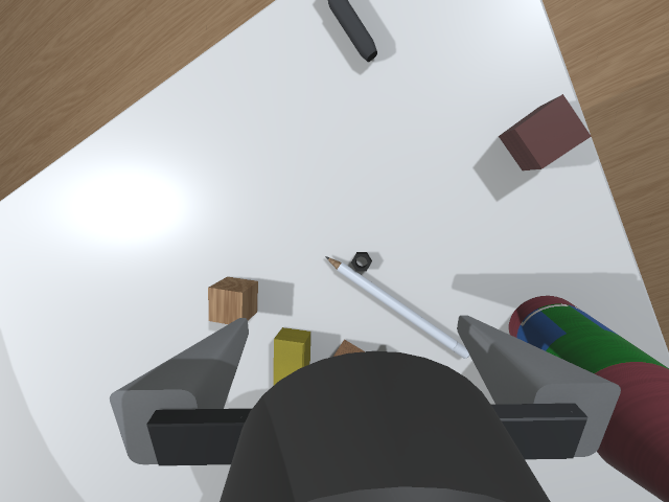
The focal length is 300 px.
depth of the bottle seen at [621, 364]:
13 cm
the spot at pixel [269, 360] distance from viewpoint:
25.7 cm
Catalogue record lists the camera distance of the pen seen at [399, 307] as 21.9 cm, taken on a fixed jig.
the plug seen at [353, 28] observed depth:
18.2 cm
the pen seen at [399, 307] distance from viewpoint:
21.9 cm
